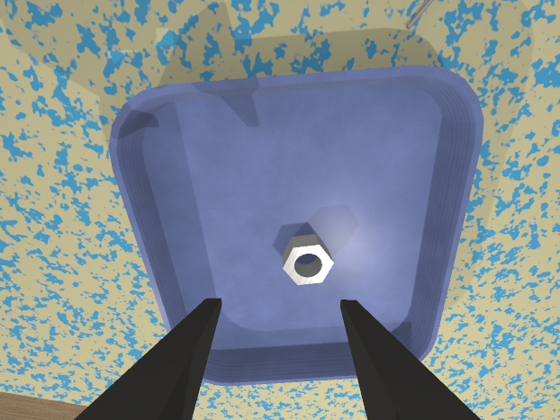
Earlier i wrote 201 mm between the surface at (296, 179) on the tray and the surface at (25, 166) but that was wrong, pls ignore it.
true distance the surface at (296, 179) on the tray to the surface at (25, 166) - 223 mm
